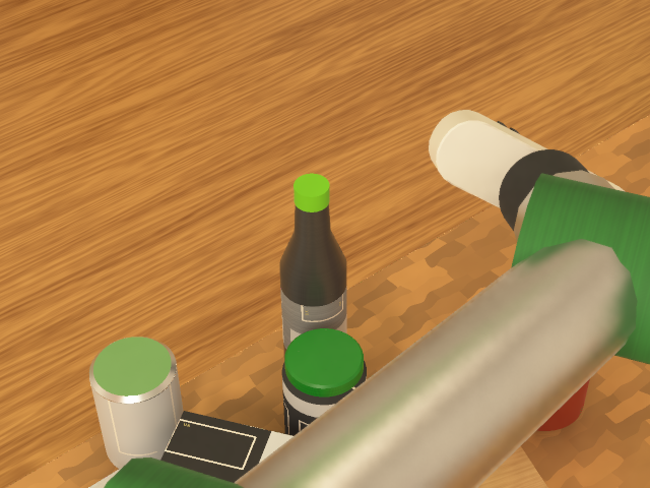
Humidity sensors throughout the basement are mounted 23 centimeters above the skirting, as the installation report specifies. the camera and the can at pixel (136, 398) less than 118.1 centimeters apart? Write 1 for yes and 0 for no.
1

